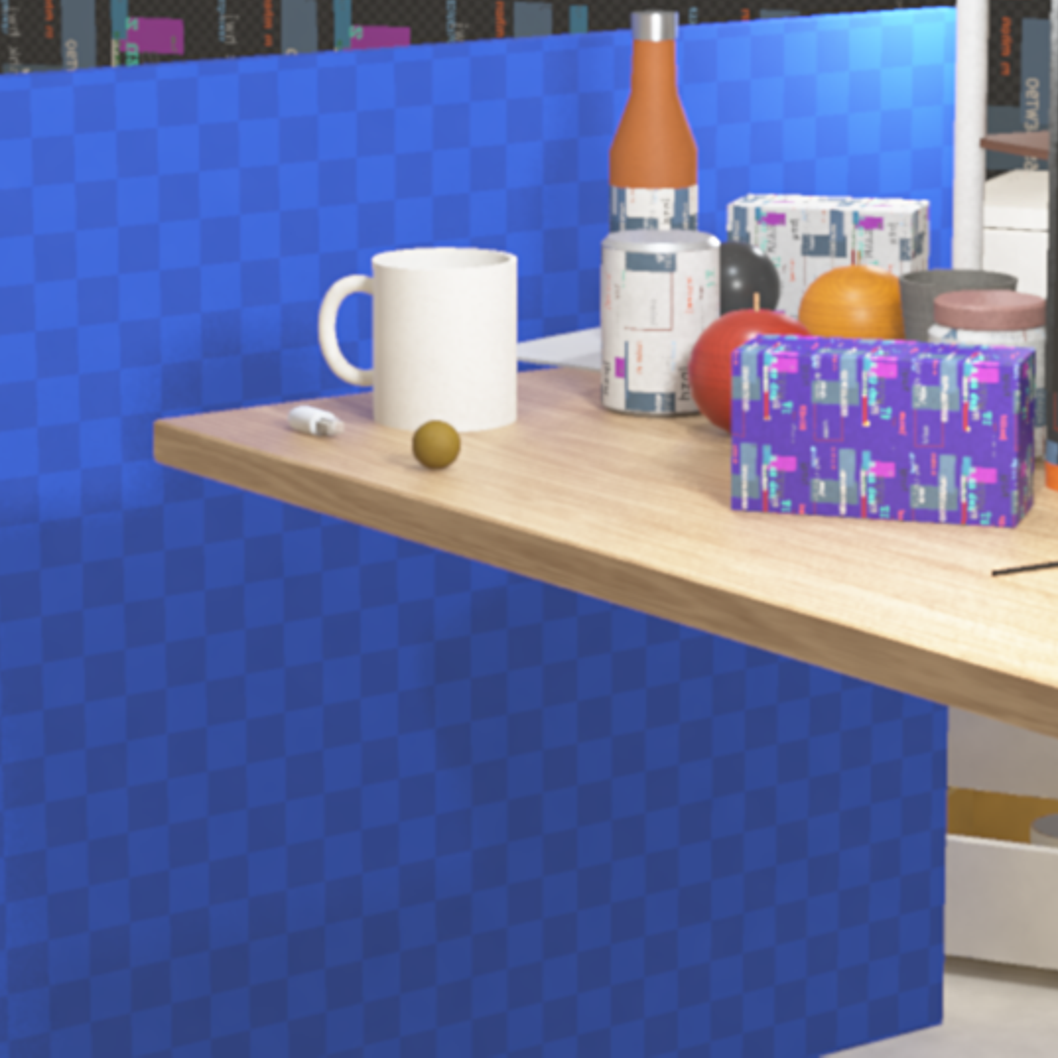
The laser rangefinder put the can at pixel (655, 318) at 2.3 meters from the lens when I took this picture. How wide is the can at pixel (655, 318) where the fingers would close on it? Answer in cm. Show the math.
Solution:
Distance = 230.0 cm (as stated)
Edge pixels: (601, 323), (710, 323)
Size in pixels = 710 − 601 = 109 px
Focal length ≈ 3910 px
Actual size = distance × size in pixels / focal length = 230.0 × 109 / 3910 = 6.4 cm
